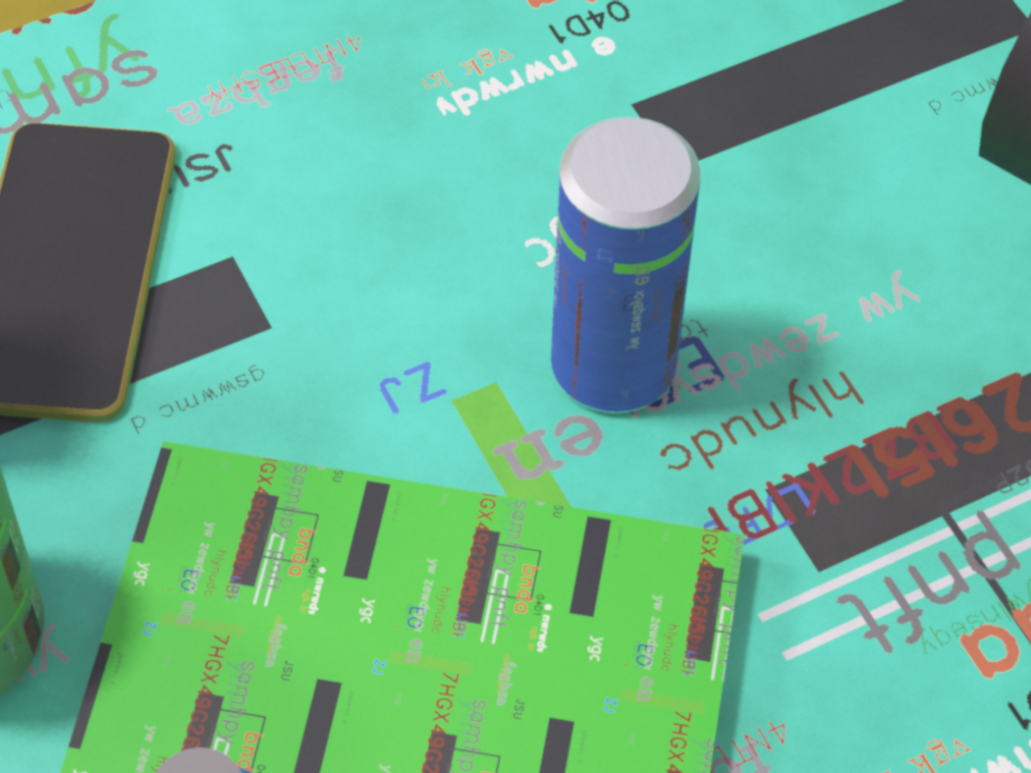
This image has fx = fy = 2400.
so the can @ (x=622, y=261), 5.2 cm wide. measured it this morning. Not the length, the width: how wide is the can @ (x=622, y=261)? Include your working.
Actual span ≈ 5.2 cm (from the question)
There's nothing to calculate: the width is 5.2 cm.
